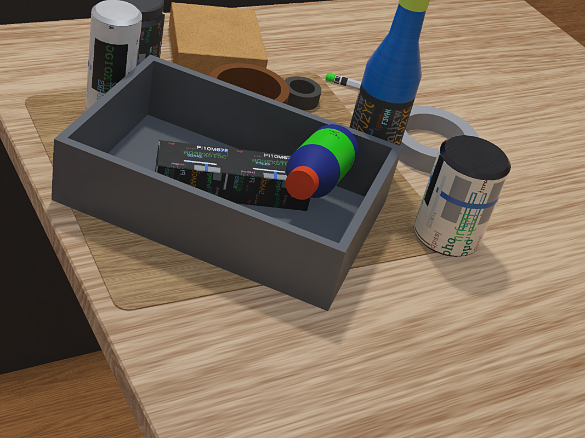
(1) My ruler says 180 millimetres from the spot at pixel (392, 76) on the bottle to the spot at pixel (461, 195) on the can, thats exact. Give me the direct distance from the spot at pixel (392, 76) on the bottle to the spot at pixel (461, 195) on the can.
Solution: 180 millimetres
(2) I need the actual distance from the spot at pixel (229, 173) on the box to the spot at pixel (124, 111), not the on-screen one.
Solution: approx. 183 millimetres
